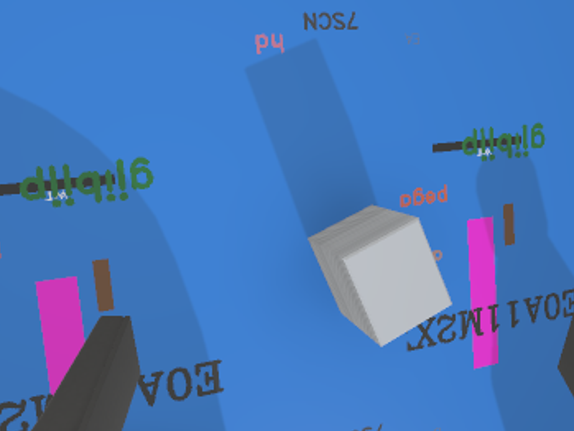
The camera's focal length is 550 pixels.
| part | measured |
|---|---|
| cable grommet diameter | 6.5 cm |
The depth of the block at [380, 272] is 19.5 cm.
